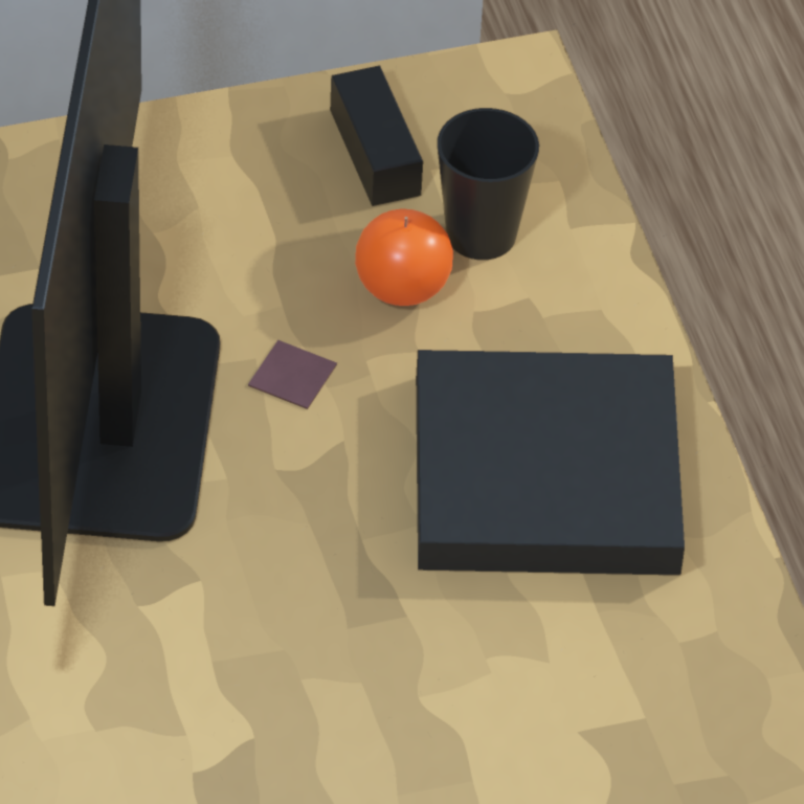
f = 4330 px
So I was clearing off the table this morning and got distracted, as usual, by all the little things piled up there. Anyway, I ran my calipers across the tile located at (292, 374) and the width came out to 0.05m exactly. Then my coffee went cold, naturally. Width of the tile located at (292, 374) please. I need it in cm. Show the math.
Physical span = 5.0 cm (as stated)
Answer: 5.0 cm
